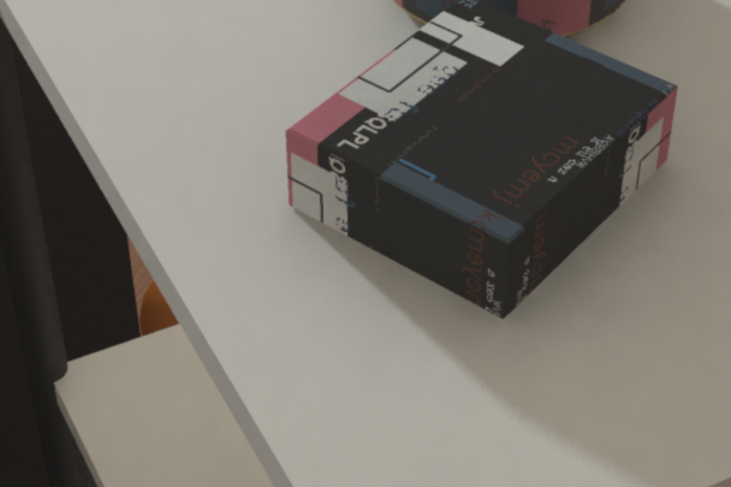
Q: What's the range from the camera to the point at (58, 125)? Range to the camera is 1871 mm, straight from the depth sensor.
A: 1871 mm
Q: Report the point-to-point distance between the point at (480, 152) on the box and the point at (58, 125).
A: 1351 mm
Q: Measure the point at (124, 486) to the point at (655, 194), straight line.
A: 385 mm
